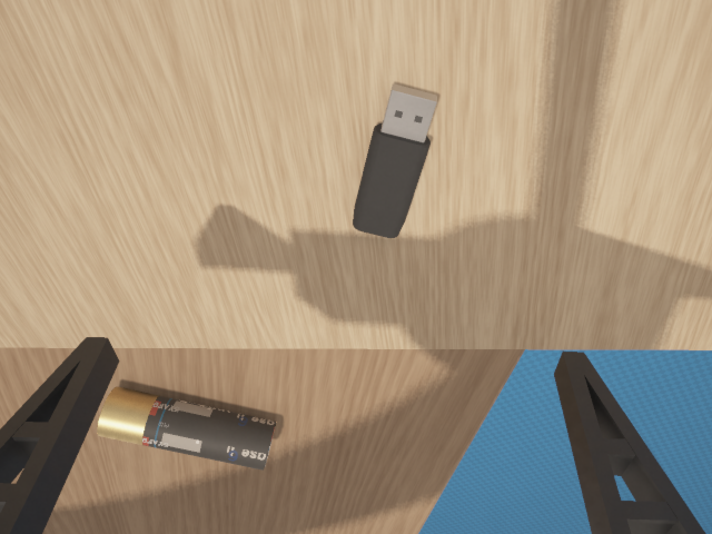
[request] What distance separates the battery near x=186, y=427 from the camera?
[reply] Approximately 0.235 m.
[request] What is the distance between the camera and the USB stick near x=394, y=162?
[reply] Approximately 0.15 m.
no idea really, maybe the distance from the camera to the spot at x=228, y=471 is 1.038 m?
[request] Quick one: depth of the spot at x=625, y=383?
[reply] Approximately 1.255 m.
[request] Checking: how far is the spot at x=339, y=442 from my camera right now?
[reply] Approximately 0.259 m.
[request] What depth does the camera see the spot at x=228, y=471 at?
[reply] Approximately 0.288 m.
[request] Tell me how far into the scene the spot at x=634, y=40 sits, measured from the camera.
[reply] Approximately 0.129 m.
